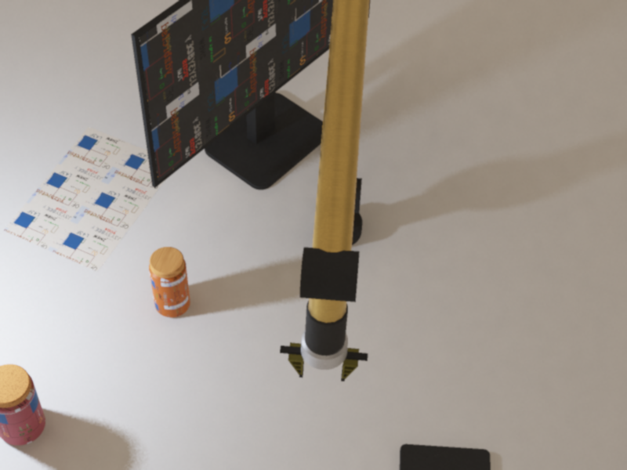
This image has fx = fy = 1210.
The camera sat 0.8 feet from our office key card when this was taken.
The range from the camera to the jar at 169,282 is 6.8 feet.
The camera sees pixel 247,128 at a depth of 7.9 feet.
